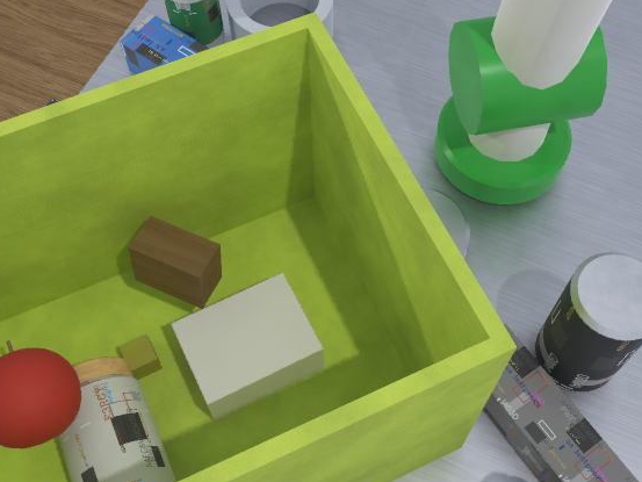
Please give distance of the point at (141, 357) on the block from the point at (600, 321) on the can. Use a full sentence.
Going straight from the point at (141, 357) on the block to the point at (600, 321) on the can covers 34.2 centimetres.
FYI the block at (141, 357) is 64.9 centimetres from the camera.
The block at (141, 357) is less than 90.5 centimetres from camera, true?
yep
